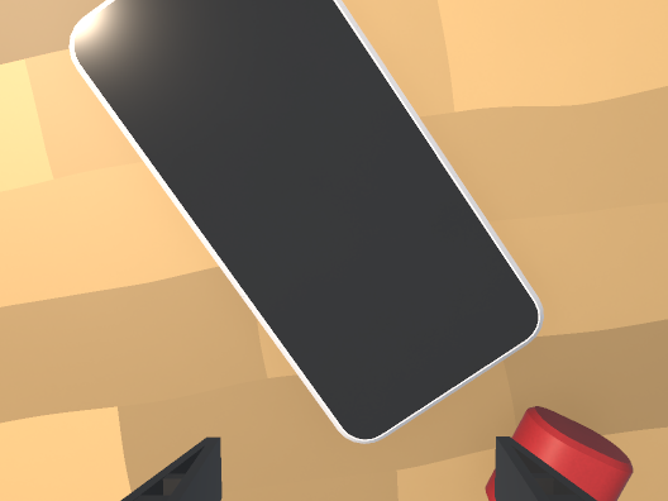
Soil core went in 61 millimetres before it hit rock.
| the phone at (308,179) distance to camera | 178 millimetres |
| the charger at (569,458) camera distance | 169 millimetres |
